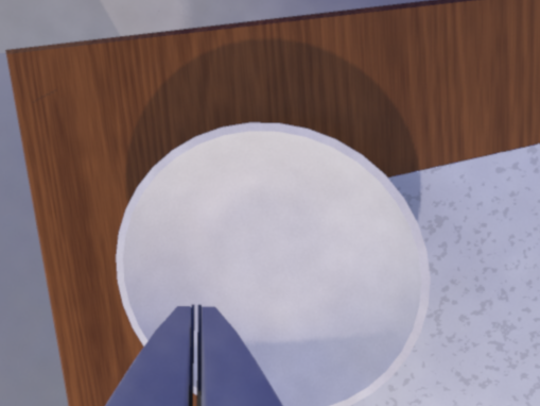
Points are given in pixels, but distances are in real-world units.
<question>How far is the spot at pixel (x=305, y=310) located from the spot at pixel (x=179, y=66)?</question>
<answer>4.6 in</answer>
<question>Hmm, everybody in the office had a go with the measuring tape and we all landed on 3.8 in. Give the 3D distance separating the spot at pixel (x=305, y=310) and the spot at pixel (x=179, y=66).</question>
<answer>3.8 in</answer>
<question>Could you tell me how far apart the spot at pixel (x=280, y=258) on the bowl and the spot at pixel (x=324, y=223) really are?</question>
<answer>0.8 in</answer>
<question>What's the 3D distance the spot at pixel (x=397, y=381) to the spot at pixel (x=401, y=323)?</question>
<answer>1.5 in</answer>
